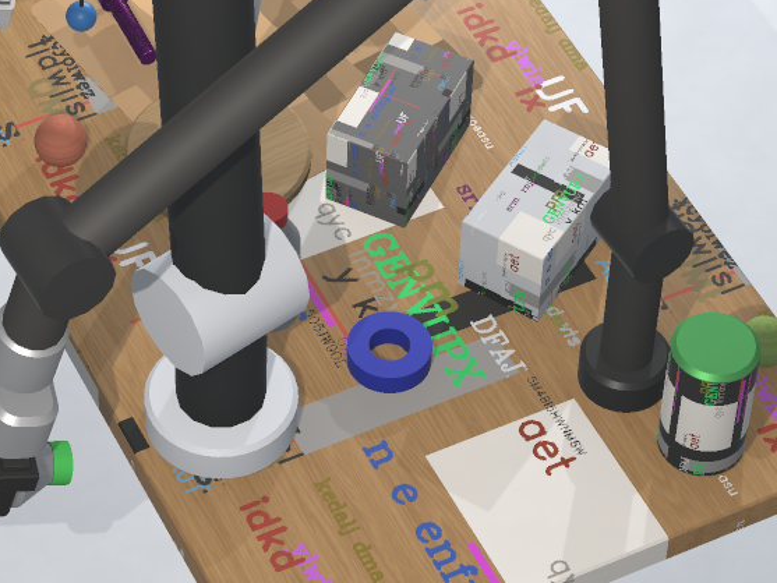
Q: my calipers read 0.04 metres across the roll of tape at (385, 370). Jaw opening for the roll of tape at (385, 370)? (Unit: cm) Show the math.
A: Physical span = 4.0 cm (as stated)
There's nothing to calculate: the width is 4.0 cm.
